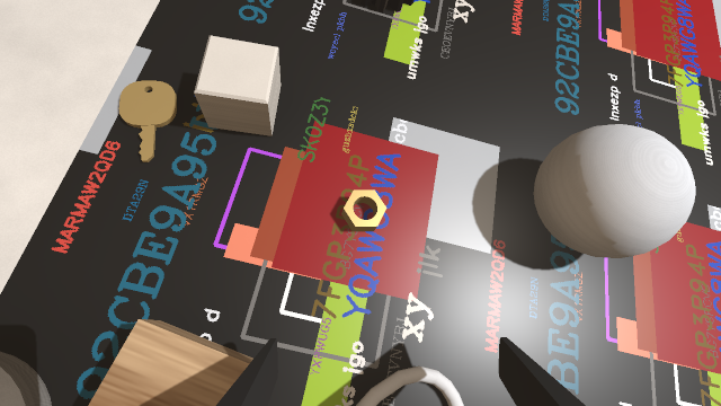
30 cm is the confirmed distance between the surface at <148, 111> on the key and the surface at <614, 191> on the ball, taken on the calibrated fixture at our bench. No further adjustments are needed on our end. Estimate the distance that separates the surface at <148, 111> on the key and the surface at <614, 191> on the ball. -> 30 cm
